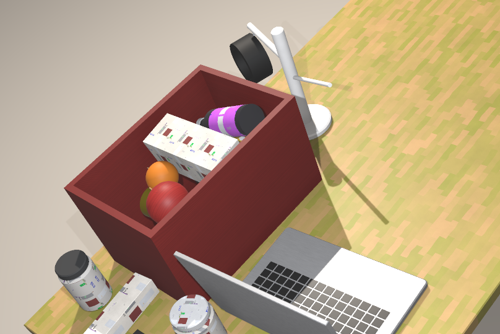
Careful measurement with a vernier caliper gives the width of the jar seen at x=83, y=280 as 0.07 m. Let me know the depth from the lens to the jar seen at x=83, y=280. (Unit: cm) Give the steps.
Physical size ~ 7.0 cm (from the question)
Edges: (68, 291), (97, 269)
Size in the image = sqrt((97 - 68)**2 + (291 - 269)**2) = 36 px
Focal length ~ 760 px
Depth = focal length * physical size / size in the image = 760 * 7.0 / 36 = 147.8 cm
